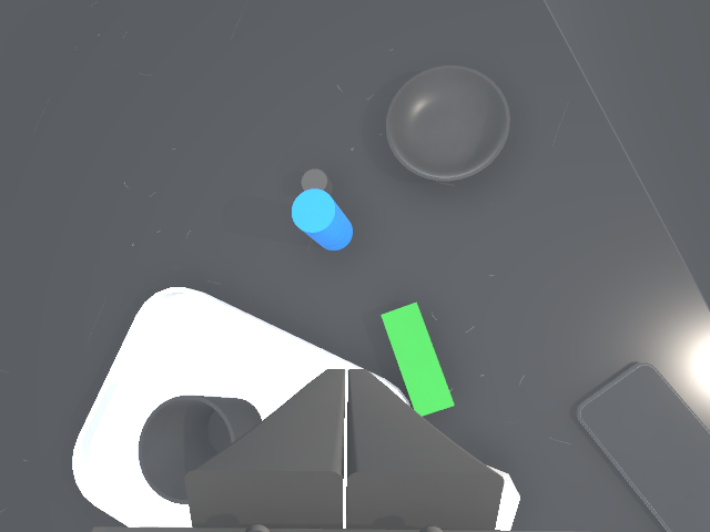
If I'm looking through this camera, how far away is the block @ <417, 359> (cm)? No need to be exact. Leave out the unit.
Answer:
42
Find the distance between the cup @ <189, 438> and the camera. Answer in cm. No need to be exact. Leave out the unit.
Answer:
43
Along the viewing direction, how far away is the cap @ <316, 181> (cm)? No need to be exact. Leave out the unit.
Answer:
46
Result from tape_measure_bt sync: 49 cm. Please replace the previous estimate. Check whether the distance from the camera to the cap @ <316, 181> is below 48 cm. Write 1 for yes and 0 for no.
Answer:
0
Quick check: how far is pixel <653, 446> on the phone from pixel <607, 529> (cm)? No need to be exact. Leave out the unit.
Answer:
8
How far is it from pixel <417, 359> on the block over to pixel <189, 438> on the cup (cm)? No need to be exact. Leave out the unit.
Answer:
22
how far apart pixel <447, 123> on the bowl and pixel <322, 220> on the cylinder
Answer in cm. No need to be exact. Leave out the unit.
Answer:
18
